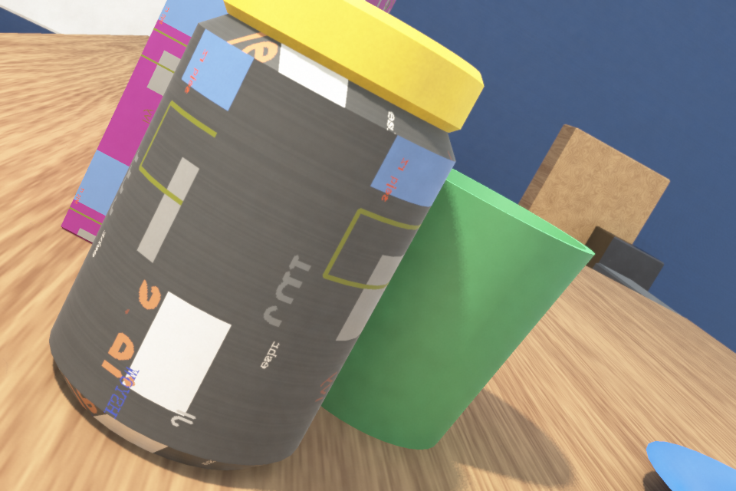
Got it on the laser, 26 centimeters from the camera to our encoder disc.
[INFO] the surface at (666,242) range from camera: 337.4 centimeters
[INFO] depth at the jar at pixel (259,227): 17 centimeters
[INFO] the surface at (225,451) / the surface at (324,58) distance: 8.7 centimeters
